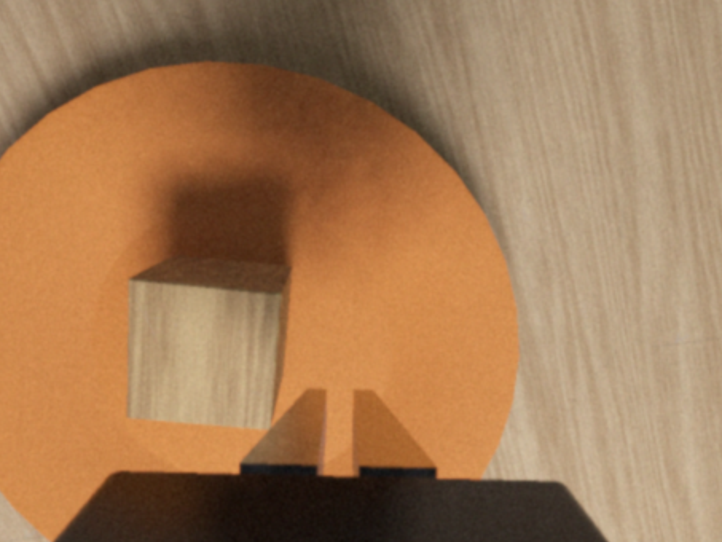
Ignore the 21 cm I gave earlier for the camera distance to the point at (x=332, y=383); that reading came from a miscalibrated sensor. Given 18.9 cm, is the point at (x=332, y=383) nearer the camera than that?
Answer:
Nope.
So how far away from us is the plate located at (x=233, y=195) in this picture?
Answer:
Roughly 20.5 cm.
